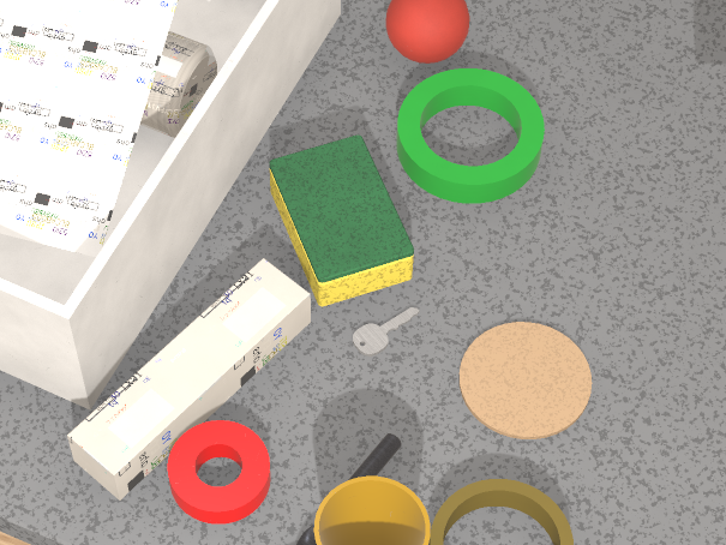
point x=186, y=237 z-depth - 1.276 meters.
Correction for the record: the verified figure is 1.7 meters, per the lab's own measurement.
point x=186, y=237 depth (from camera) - 1.7 meters.
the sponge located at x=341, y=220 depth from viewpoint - 1.689 meters.
